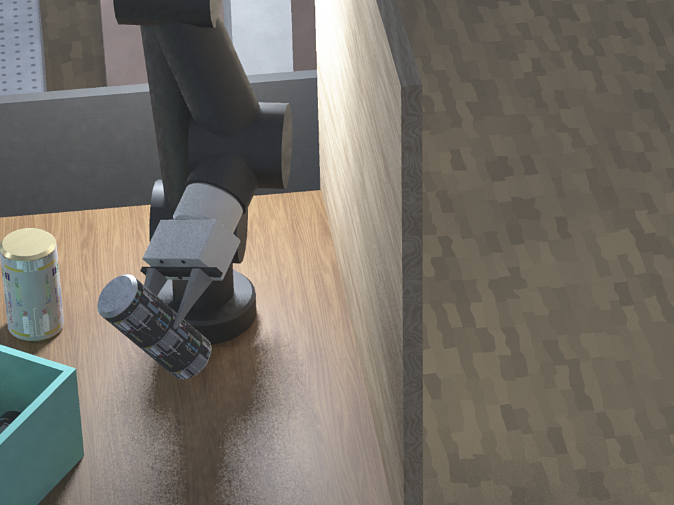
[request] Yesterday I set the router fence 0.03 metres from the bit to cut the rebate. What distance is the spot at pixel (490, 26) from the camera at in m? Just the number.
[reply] 5.6
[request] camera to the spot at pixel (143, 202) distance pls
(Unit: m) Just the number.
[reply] 3.47
